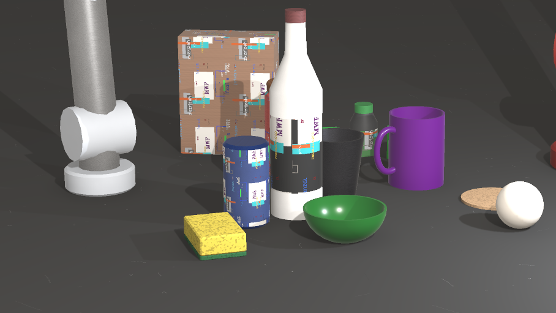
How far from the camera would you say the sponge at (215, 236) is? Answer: 187 centimeters
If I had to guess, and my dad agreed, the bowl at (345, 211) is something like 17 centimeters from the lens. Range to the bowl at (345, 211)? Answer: 200 centimeters
